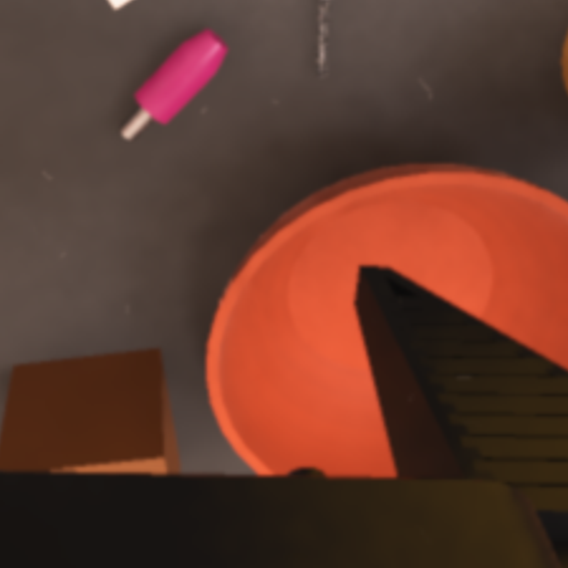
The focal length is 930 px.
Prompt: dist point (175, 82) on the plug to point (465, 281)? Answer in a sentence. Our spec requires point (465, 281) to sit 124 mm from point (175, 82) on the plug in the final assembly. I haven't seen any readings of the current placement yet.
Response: In the real scene, point (175, 82) on the plug and point (465, 281) are separated by 109 mm, point to point.

